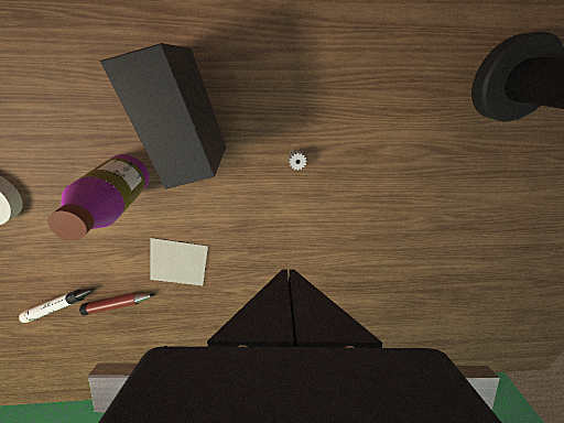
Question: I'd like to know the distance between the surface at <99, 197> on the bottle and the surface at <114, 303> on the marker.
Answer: It's about 9.8 inches.

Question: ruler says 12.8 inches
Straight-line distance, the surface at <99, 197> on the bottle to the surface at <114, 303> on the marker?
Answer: Based on your figure, 12.8 inches.

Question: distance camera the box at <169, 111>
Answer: That's 11 inches.

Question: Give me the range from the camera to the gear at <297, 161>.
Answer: Depth: 17.2 inches.

